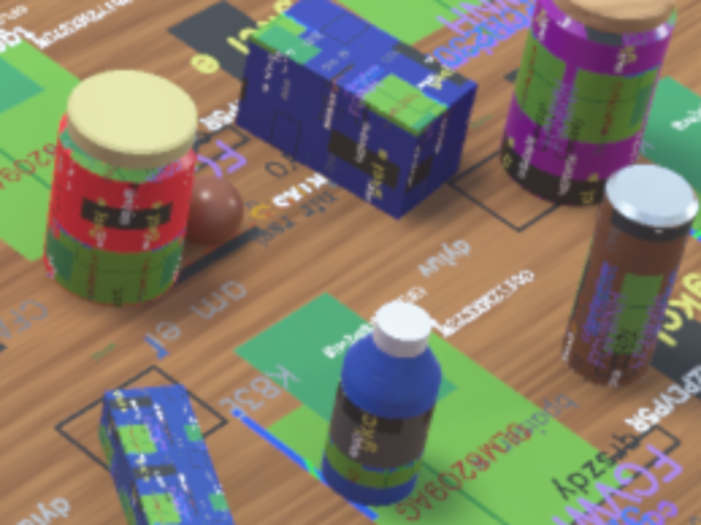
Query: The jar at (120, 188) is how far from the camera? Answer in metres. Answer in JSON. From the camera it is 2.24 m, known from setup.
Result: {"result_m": 2.24}
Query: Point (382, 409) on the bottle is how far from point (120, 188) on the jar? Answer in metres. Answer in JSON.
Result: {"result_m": 0.26}
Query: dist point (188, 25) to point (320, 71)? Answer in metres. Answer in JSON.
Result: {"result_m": 0.21}
